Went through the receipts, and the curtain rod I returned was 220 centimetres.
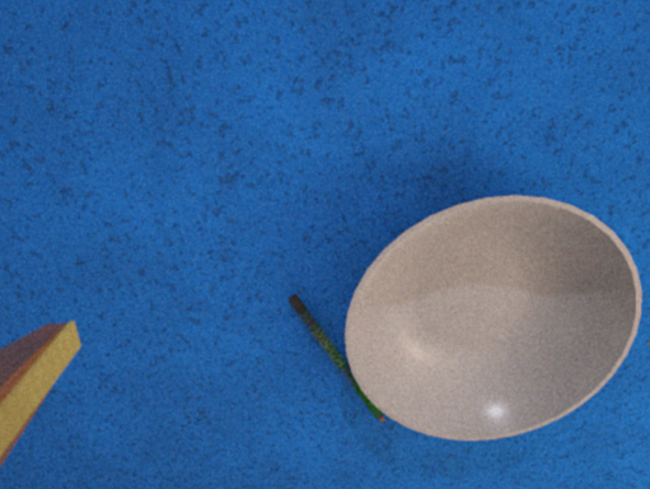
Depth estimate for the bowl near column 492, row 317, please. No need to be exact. 32 centimetres.
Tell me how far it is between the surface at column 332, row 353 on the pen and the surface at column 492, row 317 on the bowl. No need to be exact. 12 centimetres.
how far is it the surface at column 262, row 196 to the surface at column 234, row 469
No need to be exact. 25 centimetres.
